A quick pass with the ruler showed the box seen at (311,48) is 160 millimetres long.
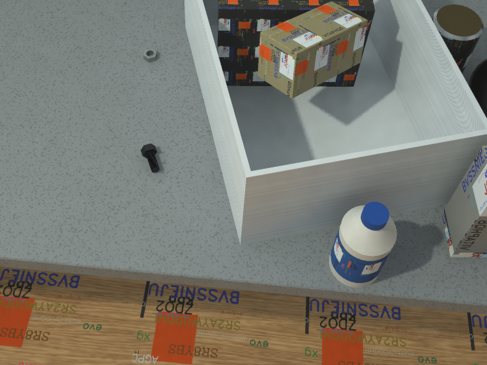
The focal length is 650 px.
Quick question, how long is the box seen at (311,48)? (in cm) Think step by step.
Real size = 16.0 cm (given)
There's nothing to calculate: the length is 16.0 cm.
